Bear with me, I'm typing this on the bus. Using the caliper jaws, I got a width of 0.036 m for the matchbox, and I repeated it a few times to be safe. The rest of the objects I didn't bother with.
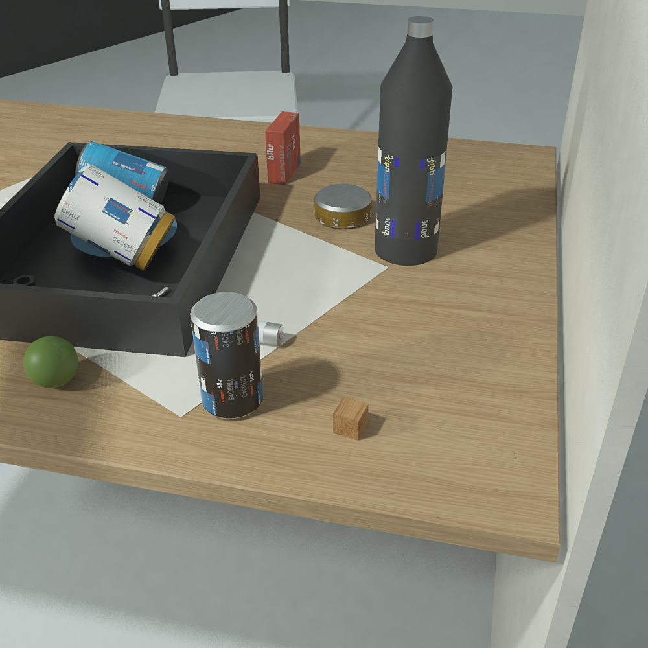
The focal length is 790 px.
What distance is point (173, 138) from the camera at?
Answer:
1.421 m.
